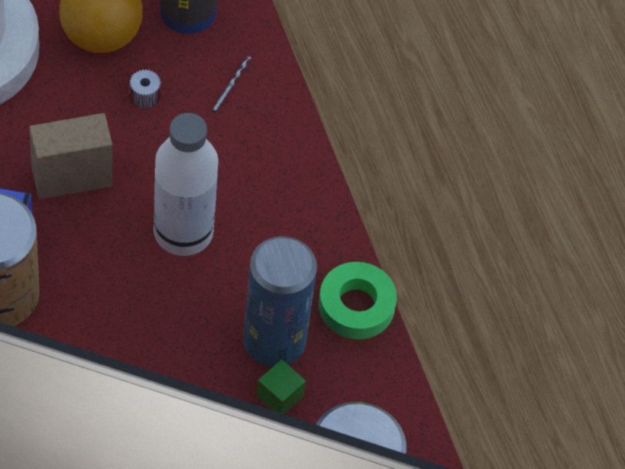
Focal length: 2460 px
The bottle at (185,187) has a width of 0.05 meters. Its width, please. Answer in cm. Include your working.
True span = 5.0 cm (from the question)
Answer: 5.0 cm
